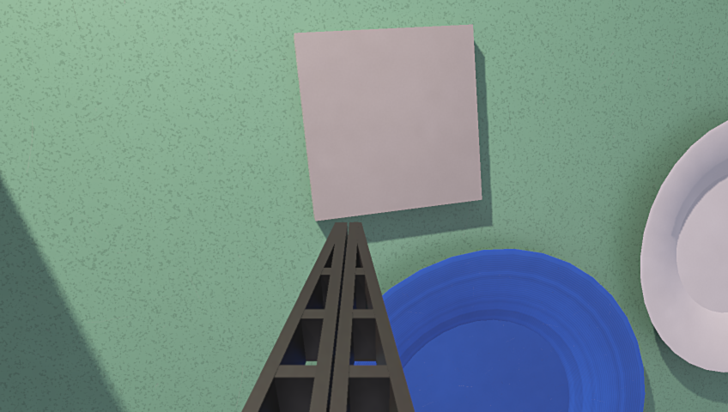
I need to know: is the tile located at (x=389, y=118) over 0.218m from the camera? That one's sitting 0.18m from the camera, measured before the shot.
No.
